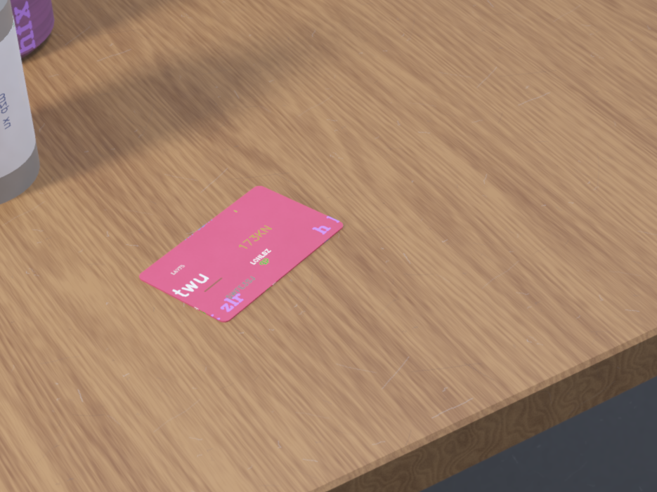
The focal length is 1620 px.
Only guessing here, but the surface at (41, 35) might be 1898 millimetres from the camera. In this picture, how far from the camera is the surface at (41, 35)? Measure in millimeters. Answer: ~886 millimetres
